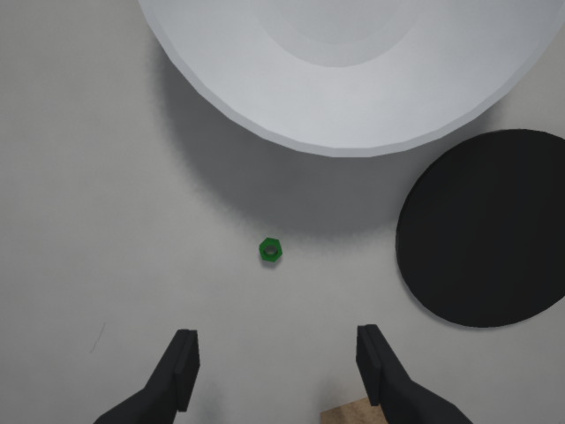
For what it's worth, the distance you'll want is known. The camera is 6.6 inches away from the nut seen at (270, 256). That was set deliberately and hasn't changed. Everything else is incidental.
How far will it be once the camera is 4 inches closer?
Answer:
2.6 inches.
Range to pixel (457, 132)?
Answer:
6.2 inches.
